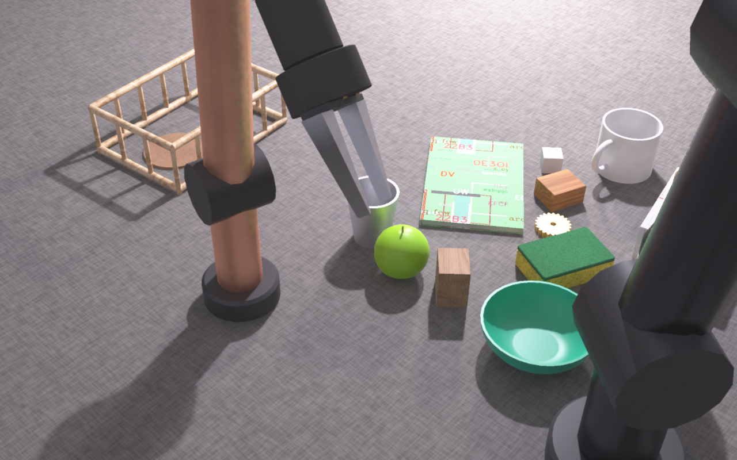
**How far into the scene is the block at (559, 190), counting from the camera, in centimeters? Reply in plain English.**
The block at (559, 190) sits 126.5 cm from the camera.

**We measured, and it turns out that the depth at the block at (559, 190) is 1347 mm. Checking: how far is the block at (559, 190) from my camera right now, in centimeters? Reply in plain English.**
The camera sees the block at (559, 190) at a depth of 134.7 cm.

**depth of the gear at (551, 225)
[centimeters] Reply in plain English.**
The camera sees the gear at (551, 225) at a depth of 132.7 cm.

